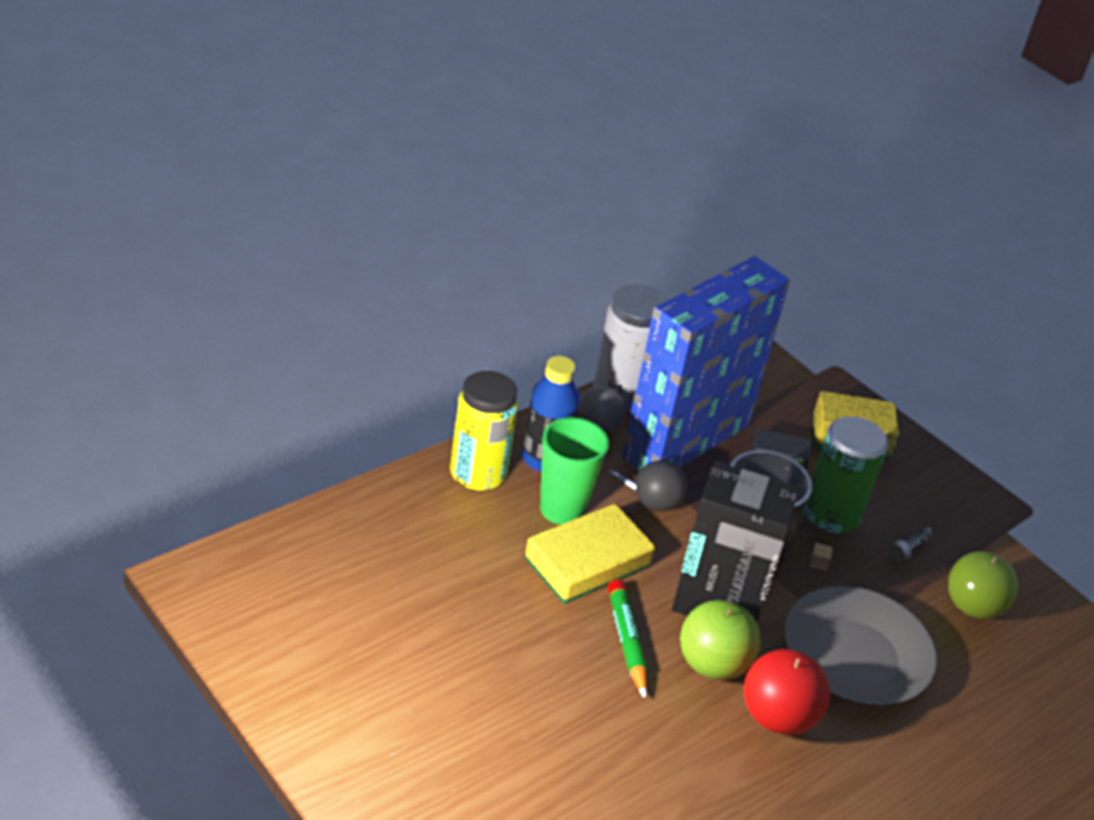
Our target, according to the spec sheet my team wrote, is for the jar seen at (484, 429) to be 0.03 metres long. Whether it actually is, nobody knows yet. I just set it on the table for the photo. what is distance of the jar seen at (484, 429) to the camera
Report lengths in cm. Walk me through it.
Physical span ≈ 13.1 cm
Edge pixels: (477, 487), (492, 372)
Span in the image = √((492 - 477)² + (487 - 372)²) = 116 px
Focal length ≈ 1640 px
Depth = focal length × physical span / span in the image = 1640 × 13.1 / 116 = 185.2 cm
